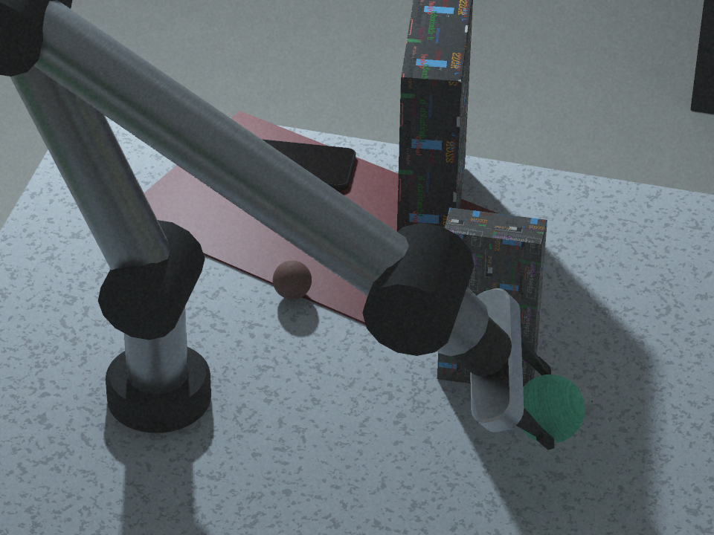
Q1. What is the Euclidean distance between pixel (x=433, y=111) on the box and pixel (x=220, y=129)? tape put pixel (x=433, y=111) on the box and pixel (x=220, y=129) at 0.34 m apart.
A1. 0.34 m

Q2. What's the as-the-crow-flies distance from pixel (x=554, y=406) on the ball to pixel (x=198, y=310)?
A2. 0.38 m

